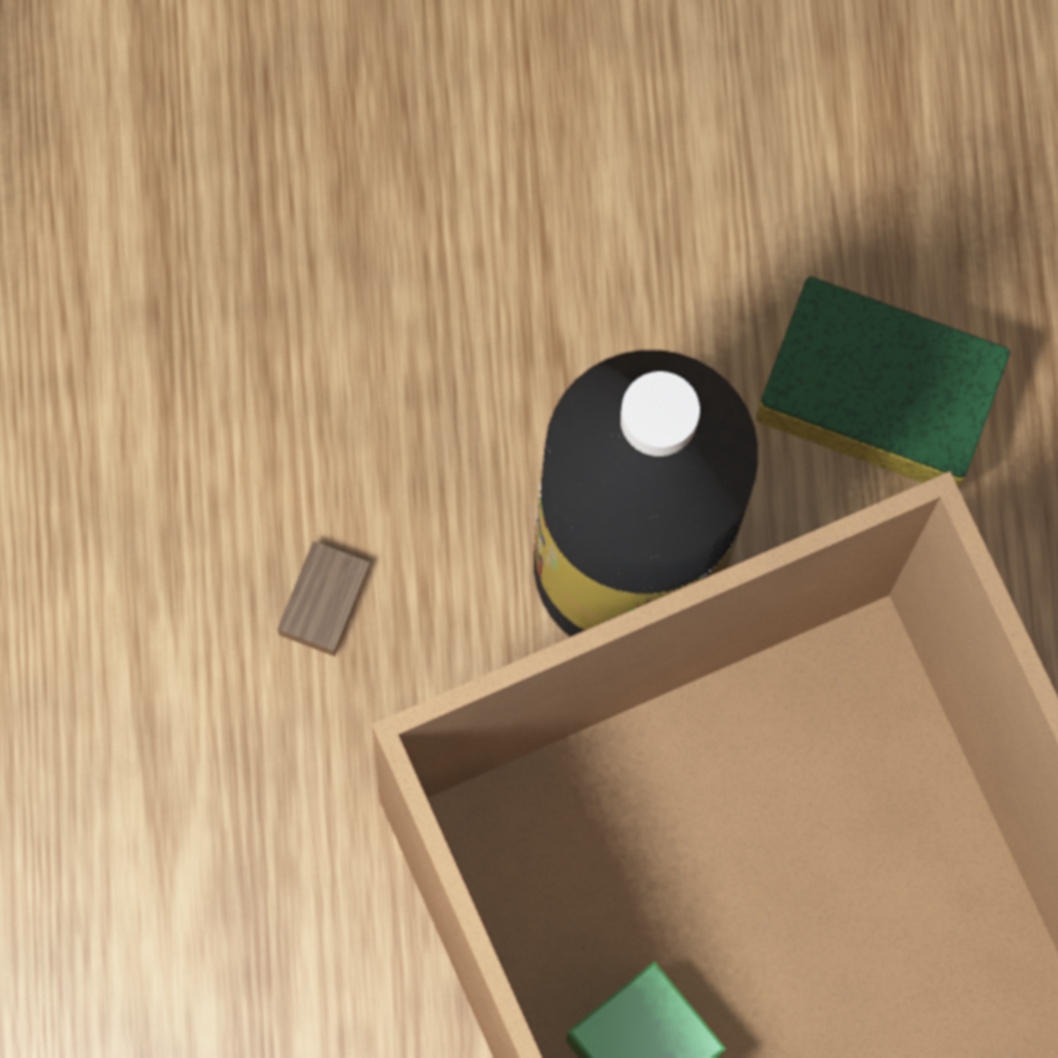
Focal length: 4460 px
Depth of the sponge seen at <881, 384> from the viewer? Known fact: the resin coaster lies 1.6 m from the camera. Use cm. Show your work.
Physical size ≈ 7.1 cm
Edge pixels: (855, 458), (909, 312)
Size in the image = √((909 - 855)² + (458 - 312)²) = 156 px
Depth = focal length × physical size / size in the image = 4460 × 7.1 / 156 = 203.0 cm
